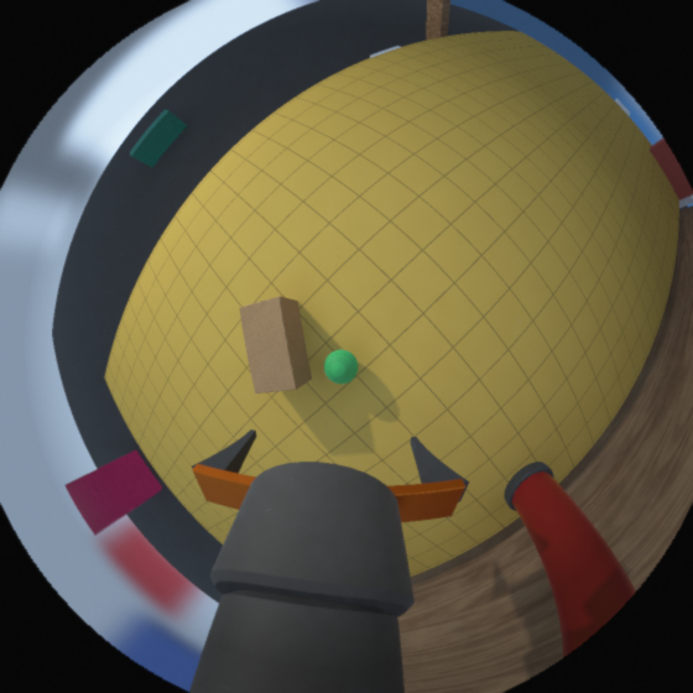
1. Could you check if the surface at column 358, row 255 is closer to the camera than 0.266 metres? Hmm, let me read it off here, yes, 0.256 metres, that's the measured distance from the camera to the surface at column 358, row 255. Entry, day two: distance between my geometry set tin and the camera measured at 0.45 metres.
Yep.
